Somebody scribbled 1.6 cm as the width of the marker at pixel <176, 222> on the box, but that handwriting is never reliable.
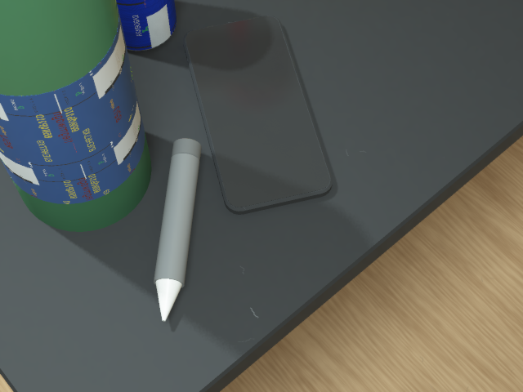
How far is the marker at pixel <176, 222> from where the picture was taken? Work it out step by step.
Real size: about 1.8 cm
Edge pixels: (161, 227), (190, 231)
Apparent size = sqrt((190 - 161)^2 + (231 - 227)^2) = 29 px
Focal length: about 850 px
Distance = focal length * real size / apparent size = 850 * 1.8 / 29 = 52.8 cm
